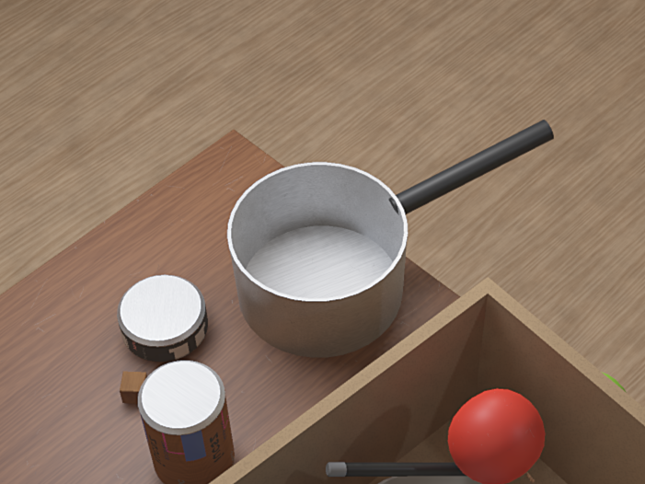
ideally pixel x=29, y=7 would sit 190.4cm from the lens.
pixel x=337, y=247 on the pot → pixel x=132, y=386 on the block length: 26cm.
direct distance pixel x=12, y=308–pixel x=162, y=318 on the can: 16.6cm.
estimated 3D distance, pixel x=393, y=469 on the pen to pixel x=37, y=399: 38.4cm.
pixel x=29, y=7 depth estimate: 256.3cm.
